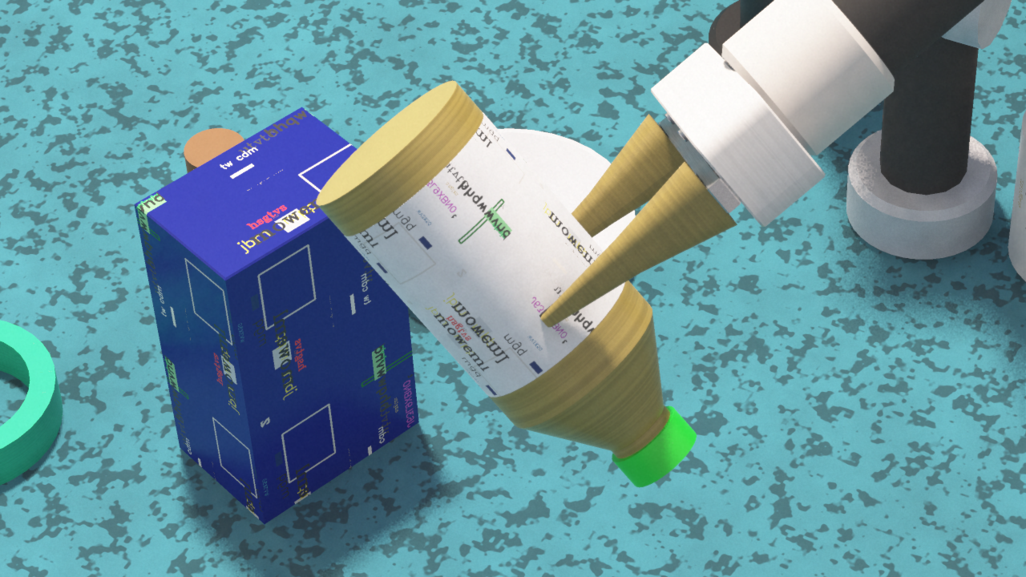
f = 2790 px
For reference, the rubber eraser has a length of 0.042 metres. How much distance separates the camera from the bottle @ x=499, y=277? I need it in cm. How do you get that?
Physical span ≈ 16.4 cm
Edges: (376, 131), (674, 467)
Span in the image = √((674 - 376)² + (467 - 131)²) = 449 px
Distance = focal length × physical span / span in the image = 2790 × 16.4 / 449 = 101.9 cm
